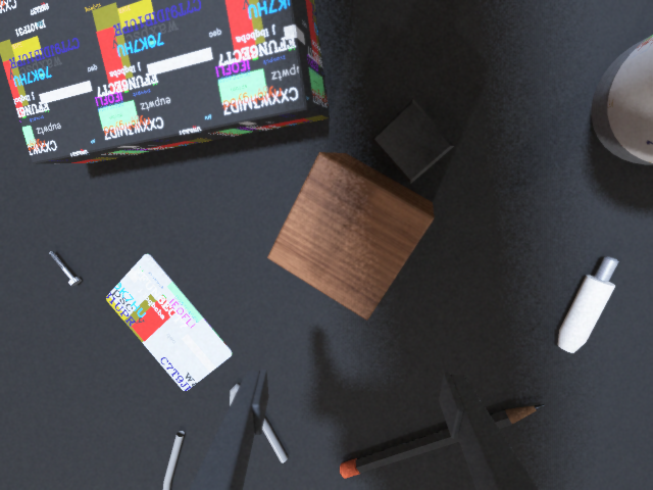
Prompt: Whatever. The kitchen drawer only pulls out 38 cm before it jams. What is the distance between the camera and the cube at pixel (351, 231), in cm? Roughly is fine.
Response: 14 cm

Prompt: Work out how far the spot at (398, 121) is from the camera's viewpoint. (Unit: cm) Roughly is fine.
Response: 14 cm

